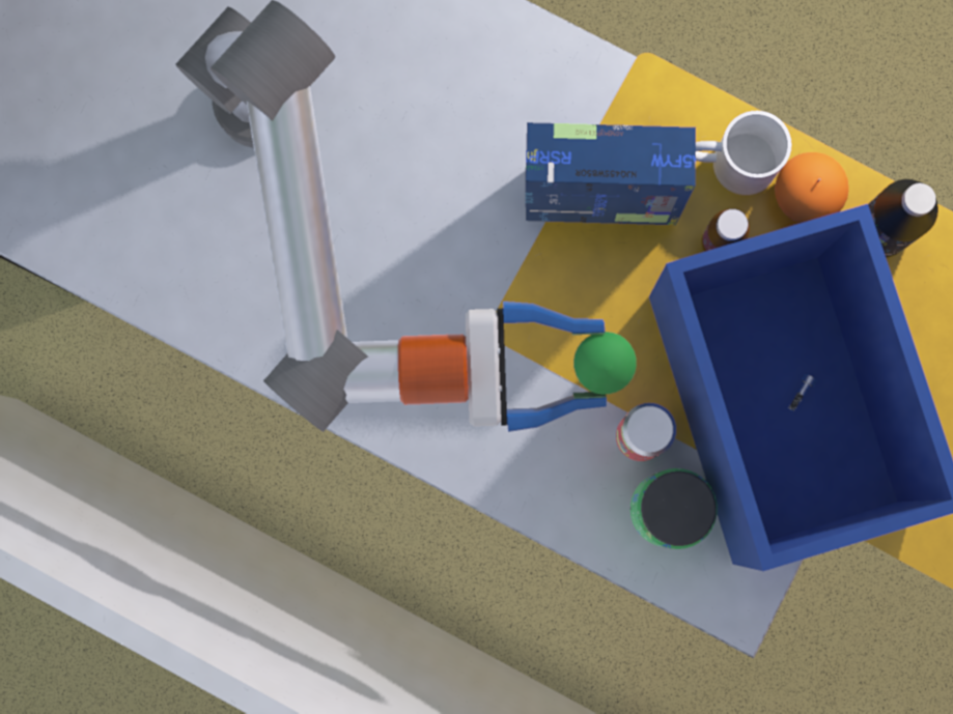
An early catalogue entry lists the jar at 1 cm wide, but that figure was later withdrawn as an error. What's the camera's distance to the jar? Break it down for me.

Actual span ≈ 8.5 cm
Edge pixels: (631, 508), (717, 508)
Span in pixels = 717 - 631 = 86 px
Focal length ≈ 1550 px
Distance = focal length · actual span / span in pixels = 1550 · 8.5 / 86 = 153.2 cm
